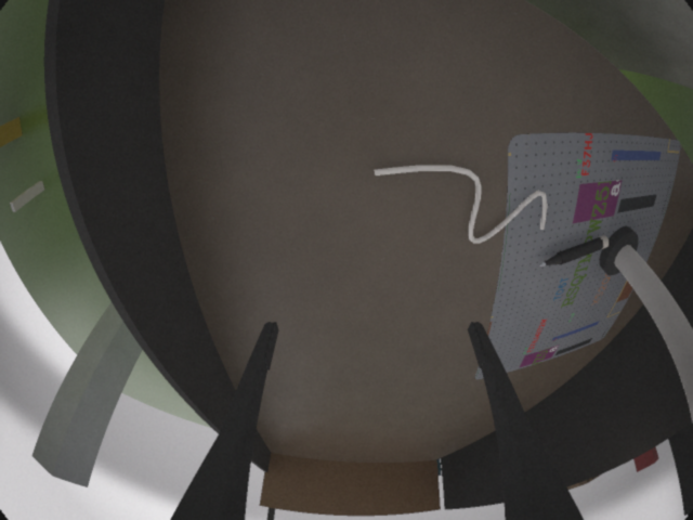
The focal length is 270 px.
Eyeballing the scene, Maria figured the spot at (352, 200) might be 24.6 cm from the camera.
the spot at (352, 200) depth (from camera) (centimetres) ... 27.2
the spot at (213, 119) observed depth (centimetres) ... 21.7
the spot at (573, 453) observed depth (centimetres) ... 47
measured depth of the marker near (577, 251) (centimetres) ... 27.4
